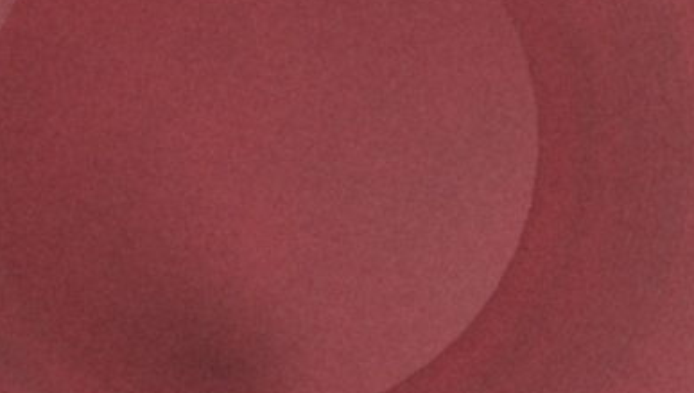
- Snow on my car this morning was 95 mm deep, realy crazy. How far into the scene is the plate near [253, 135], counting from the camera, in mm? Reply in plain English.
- About 176 mm.
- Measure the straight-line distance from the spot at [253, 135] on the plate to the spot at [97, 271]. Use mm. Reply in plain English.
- Approximately 43 mm.
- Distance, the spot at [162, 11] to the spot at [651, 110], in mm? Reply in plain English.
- 102 mm
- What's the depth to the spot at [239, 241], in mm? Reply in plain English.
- It's roughly 178 mm from the lens.
